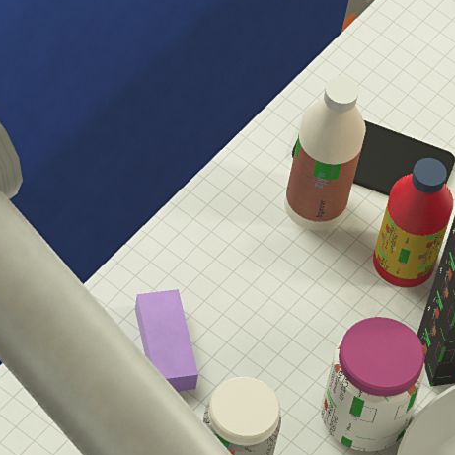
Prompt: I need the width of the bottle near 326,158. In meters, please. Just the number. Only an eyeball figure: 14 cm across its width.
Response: 0.06

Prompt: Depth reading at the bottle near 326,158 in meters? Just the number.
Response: 2.35

